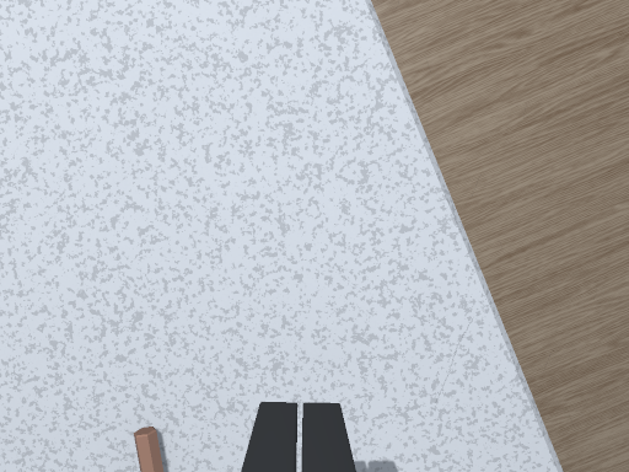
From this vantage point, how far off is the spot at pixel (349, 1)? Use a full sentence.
The spot at pixel (349, 1) has a depth from the camera of 16.9 centimetres.

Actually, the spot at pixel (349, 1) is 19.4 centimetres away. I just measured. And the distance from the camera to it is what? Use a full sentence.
The distance between the lens and the spot at pixel (349, 1) is 19.4 centimetres.

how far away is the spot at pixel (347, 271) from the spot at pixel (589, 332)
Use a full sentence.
Taking depth into account, the spot at pixel (589, 332) and the spot at pixel (347, 271) are 104.4 centimetres apart.

